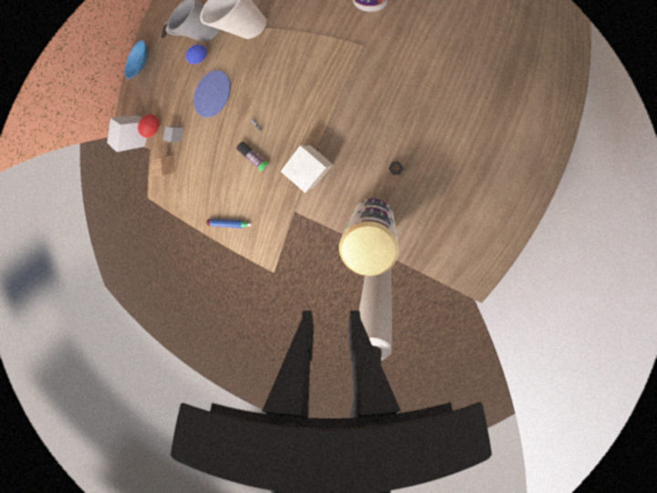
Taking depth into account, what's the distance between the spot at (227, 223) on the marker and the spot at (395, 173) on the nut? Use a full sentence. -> The Euclidean distance from the spot at (227, 223) on the marker to the spot at (395, 173) on the nut measures 314 mm.
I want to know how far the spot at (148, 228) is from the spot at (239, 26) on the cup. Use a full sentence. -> Taking depth into account, the spot at (239, 26) on the cup and the spot at (148, 228) are 2379 mm apart.
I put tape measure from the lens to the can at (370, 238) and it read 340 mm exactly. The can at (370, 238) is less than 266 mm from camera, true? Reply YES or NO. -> NO
